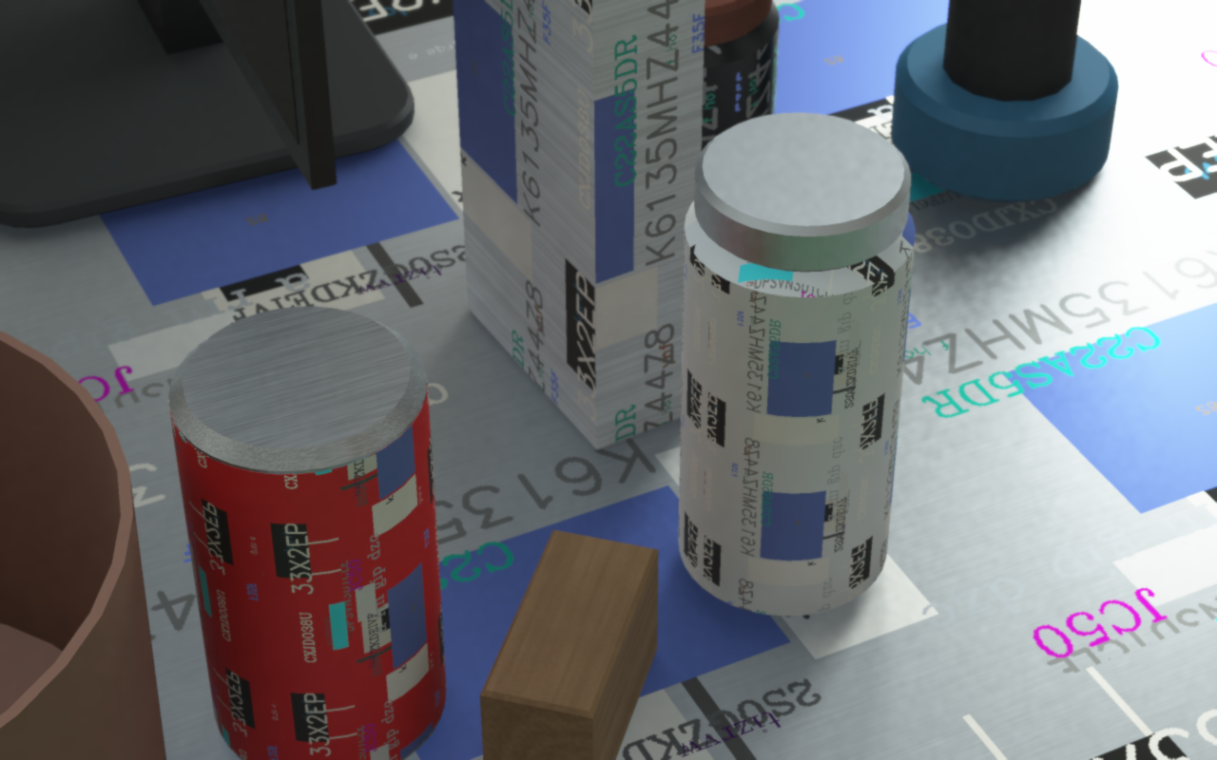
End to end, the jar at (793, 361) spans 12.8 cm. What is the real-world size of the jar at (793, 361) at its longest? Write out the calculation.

Actual size = 12.8 cm (as stated)
Answer: 12.8 cm
